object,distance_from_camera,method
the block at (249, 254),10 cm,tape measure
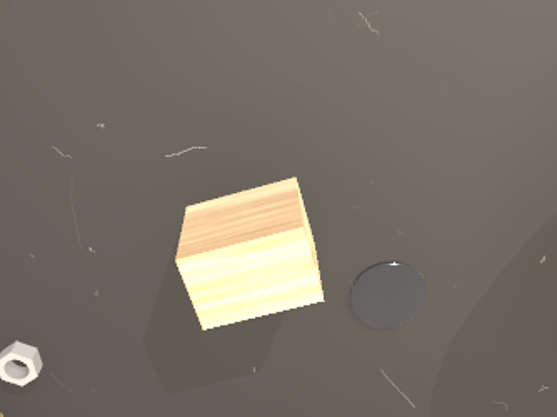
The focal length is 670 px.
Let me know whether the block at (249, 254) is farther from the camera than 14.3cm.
No.

